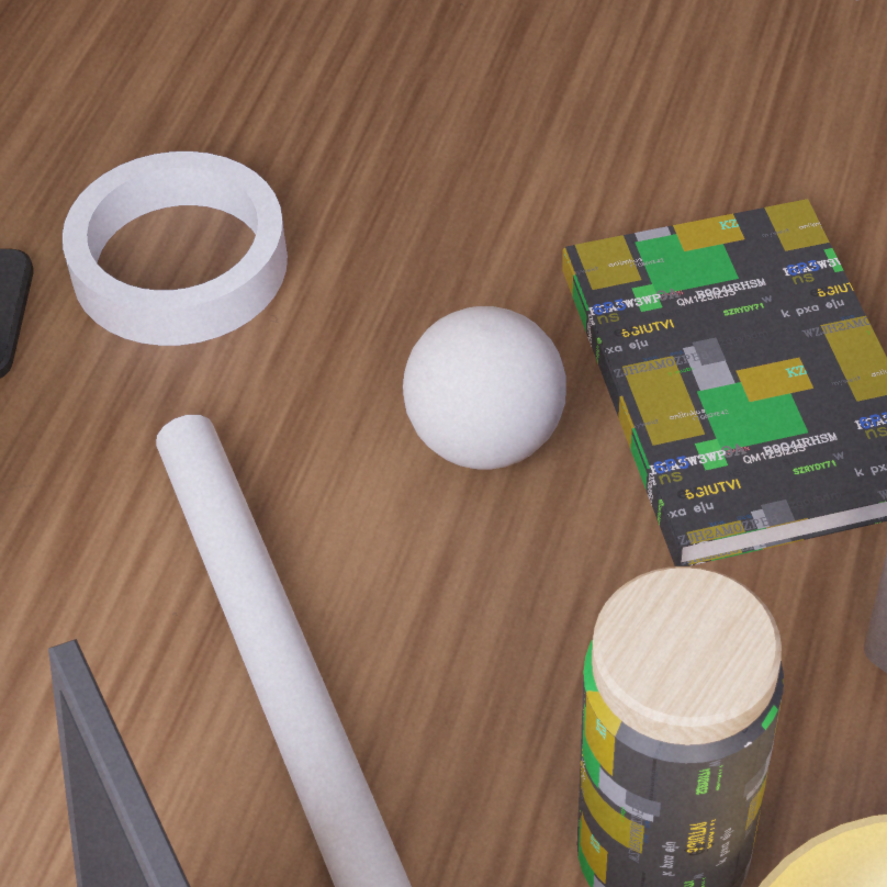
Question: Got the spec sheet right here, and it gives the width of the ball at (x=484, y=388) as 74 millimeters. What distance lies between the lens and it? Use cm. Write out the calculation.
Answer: True size ≈ 7.4 cm (as stated)
Endpoints: (427, 330), (542, 445)
Apparent size = √((542 − 427)² + (445 − 330)²) = 163 px
Focal length ≈ 1990 px
Depth = focal length × true size ÷ apparent size = 1990 × 7.4 ÷ 163 = 90.3 cm
